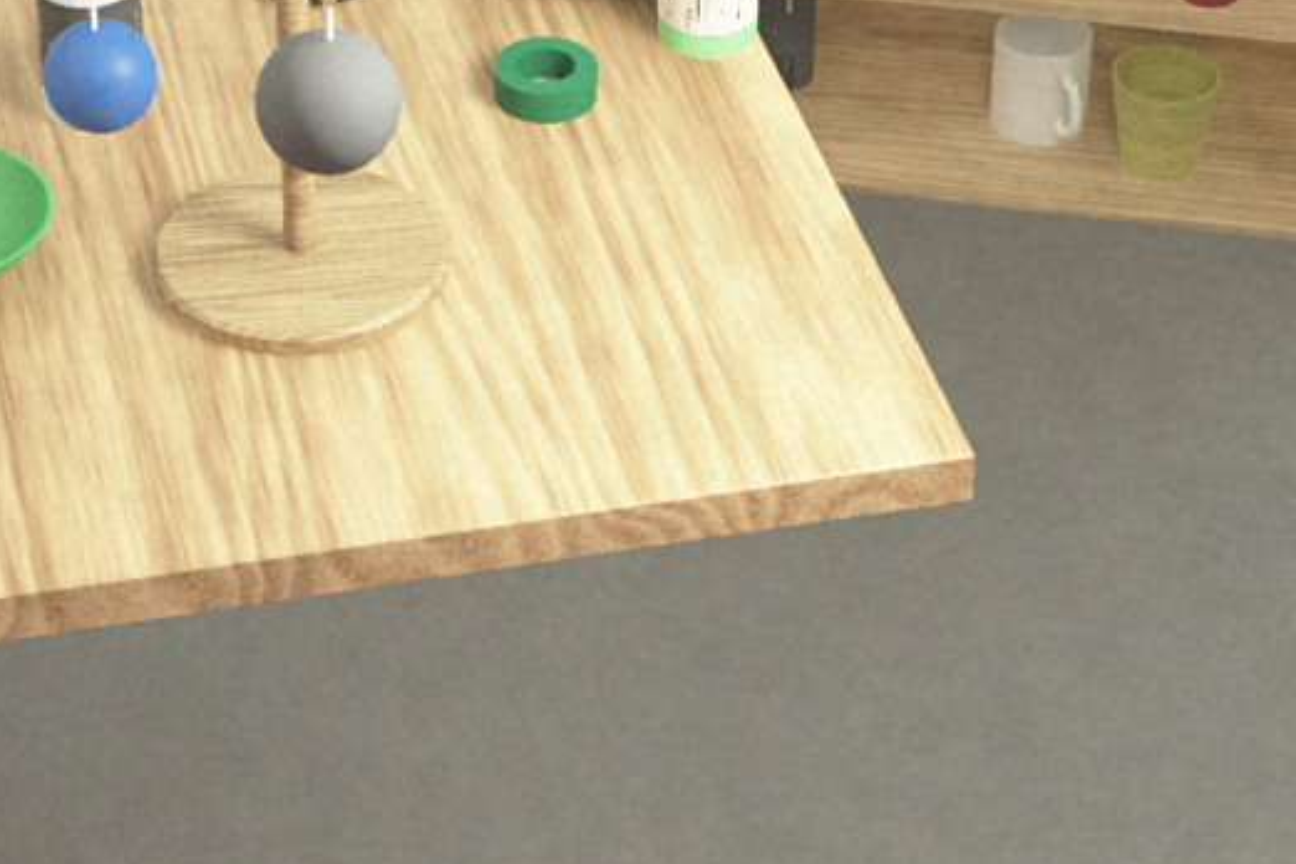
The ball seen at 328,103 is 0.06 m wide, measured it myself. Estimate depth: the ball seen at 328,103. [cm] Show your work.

Actual size = 6.0 cm (from the question)
Edges: (254, 101), (400, 101)
Size in pixels = 400 - 254 = 146 px
Focal length ≈ 4560 px
Distance from the camera = focal length * actual size / size in pixels = 4560 * 6.0 / 146 = 187.4 cm
